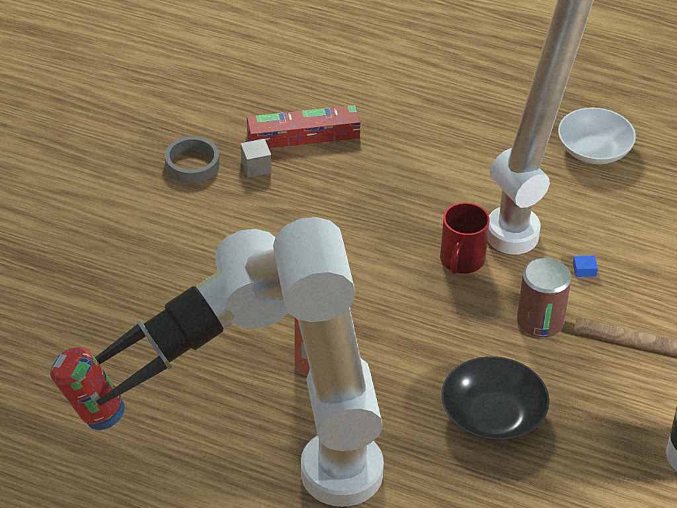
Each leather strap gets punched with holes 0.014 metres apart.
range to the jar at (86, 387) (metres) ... 2.3
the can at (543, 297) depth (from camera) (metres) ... 2.7
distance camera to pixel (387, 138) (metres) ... 3.09
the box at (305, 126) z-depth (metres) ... 3.05
